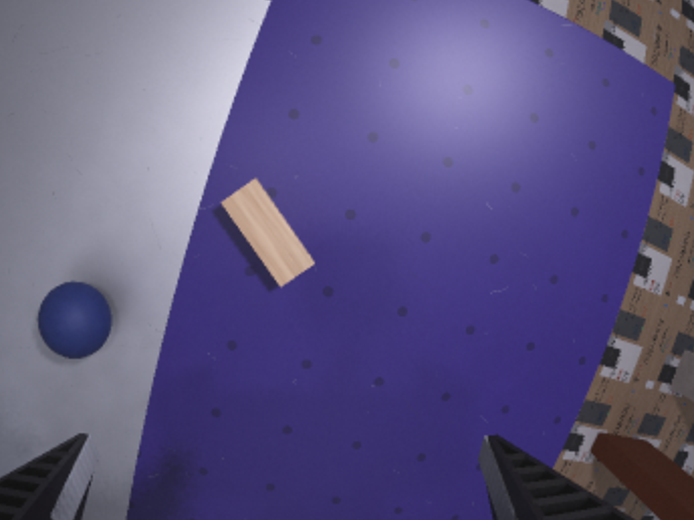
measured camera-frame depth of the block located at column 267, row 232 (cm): 33.2
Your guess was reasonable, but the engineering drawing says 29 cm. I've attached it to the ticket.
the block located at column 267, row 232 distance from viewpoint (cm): 29
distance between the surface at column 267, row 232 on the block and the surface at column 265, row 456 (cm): 16.3
